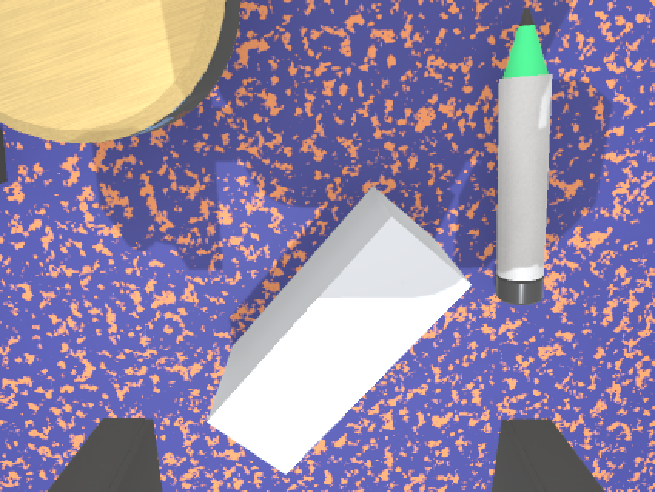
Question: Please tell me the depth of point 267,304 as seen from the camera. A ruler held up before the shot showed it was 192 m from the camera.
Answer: That 192 m doesn't fit this picture. I'd estimate 192 mm.

